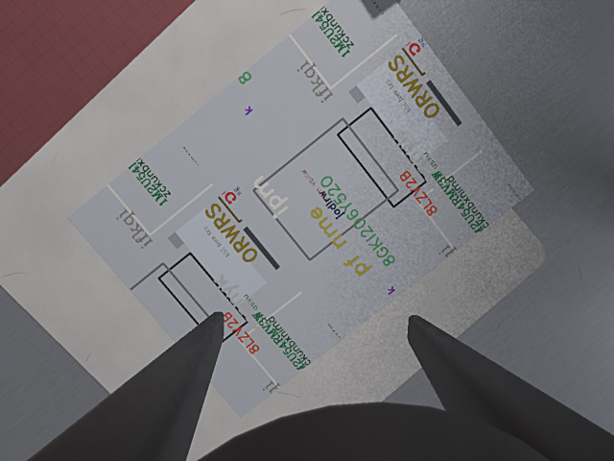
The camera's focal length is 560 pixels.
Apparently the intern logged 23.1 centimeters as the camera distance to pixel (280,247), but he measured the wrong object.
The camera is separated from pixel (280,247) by 43.9 centimeters.
